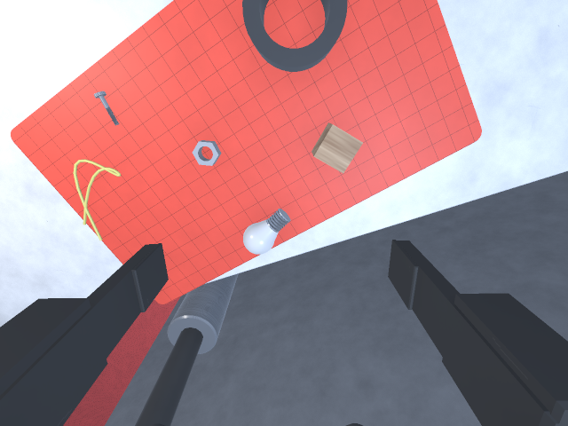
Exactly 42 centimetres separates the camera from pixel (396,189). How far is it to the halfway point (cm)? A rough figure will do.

21 centimetres

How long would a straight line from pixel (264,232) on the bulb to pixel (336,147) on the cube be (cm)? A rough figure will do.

15 centimetres

